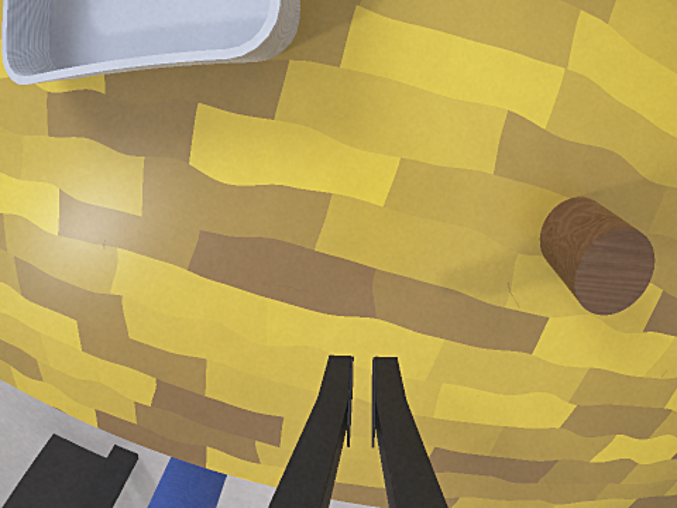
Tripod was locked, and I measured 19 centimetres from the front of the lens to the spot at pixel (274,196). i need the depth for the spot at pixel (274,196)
19 centimetres

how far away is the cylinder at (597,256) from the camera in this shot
approx. 14 centimetres

